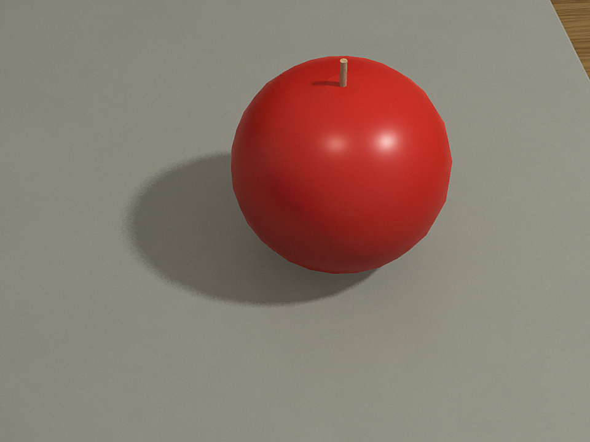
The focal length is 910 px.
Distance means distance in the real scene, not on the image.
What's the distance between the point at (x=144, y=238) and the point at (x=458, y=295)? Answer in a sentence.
The distance from the point at (x=144, y=238) to the point at (x=458, y=295) is 12.6 cm.
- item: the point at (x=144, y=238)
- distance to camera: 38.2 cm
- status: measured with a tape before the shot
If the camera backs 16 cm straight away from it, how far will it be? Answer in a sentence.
That comes to 54.2 cm.
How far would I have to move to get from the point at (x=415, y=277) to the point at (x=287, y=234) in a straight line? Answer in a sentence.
The straight-line distance between the point at (x=415, y=277) and the point at (x=287, y=234) is 6.6 cm.
